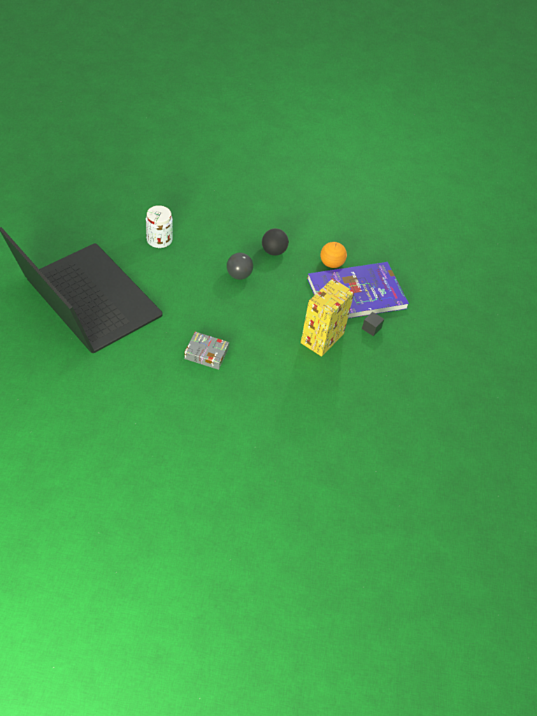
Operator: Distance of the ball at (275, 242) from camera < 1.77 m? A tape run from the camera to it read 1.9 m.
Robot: no
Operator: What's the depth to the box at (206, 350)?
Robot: about 1.72 m
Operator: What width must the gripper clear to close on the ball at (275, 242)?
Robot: about 0.06 m
